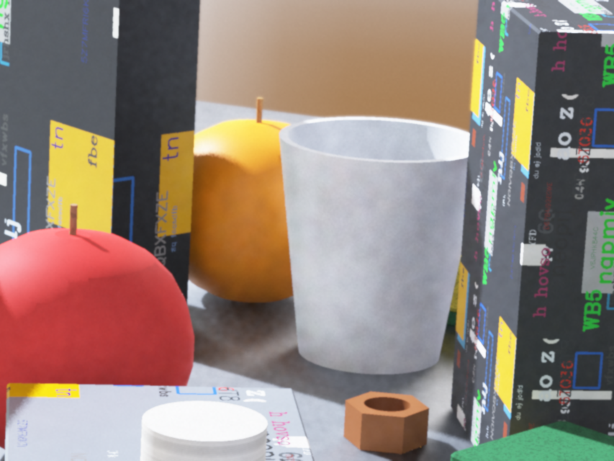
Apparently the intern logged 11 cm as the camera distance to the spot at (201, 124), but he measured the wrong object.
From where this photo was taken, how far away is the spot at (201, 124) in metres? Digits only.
5.755
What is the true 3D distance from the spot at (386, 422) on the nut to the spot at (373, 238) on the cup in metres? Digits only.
0.095
